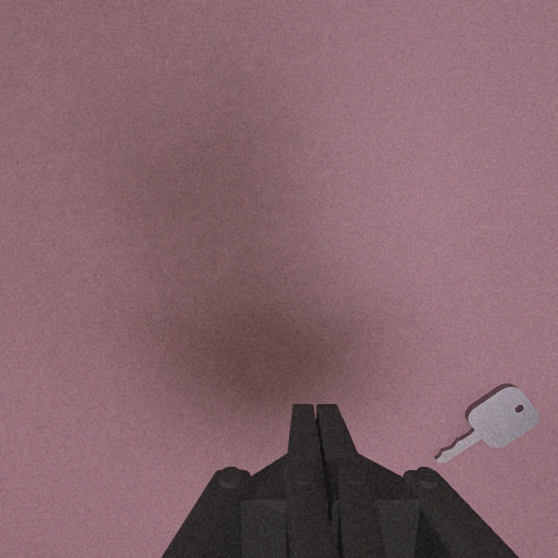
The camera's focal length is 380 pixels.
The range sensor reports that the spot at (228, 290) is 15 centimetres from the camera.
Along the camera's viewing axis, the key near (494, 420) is 16.3 centimetres out.
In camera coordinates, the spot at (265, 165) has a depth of 13.7 centimetres.
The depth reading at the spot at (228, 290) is 15 centimetres.
